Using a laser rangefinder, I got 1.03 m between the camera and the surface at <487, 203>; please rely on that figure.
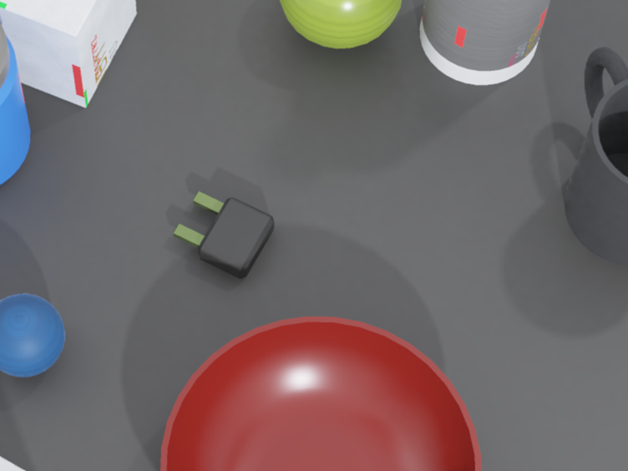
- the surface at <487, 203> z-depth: 1.03 m
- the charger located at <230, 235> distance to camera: 1 m
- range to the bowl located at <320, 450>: 0.96 m
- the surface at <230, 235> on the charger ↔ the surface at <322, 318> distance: 0.08 m
